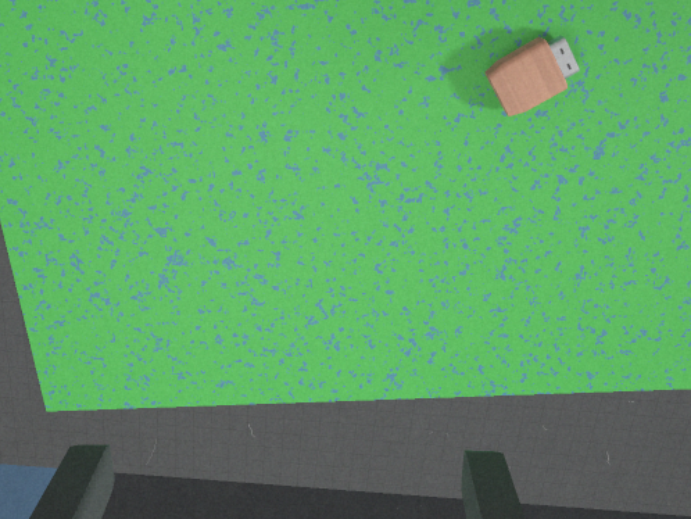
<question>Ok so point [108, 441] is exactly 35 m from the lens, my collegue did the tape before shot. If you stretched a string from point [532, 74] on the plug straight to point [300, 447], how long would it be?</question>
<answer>20.1 cm.</answer>
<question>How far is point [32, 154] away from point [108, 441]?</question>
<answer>14.4 cm.</answer>
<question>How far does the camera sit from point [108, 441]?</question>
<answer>35 m can't be right. It looks like about 35.3 cm.</answer>
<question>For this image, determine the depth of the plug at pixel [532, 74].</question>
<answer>27.1 cm.</answer>
